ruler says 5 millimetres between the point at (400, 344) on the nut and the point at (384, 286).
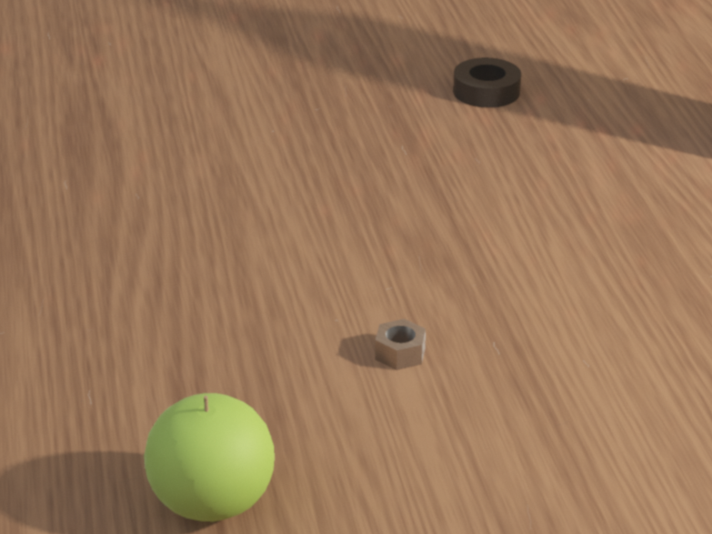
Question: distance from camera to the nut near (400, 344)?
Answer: Estimated at 1092 millimetres.

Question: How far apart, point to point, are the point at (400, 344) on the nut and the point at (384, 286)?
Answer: About 96 millimetres, going by the photo. Is 5 millimetres a typo?

